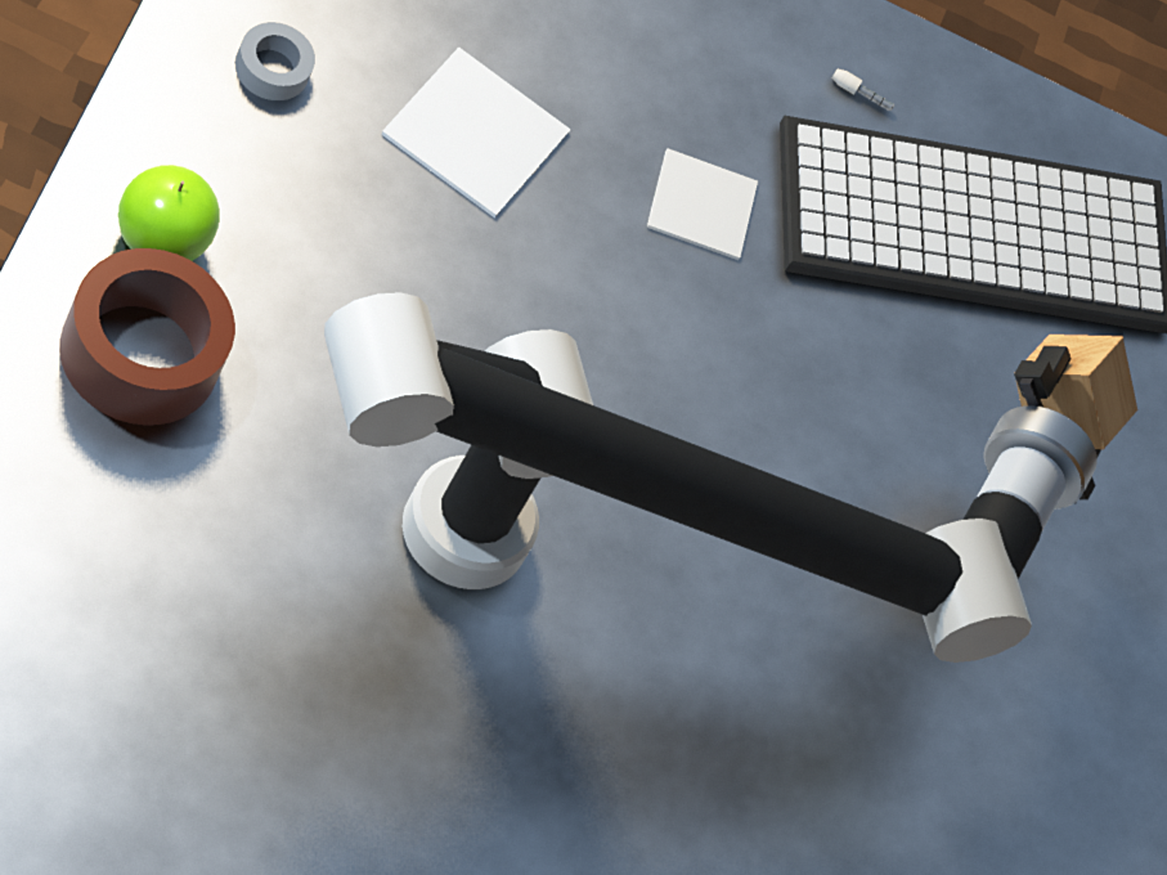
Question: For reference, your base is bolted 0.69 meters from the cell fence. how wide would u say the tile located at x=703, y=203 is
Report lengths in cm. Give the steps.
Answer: Depth ≈ 337.5 cm
Edges: (656, 187), (747, 220)
Size in the image = √((747 − 656)² + (220 − 187)²) = 97 px
Focal length ≈ 4670 px
Real size = depth × size in the image / focal length = 337.5 × 97 / 4670 = 7.0 cm
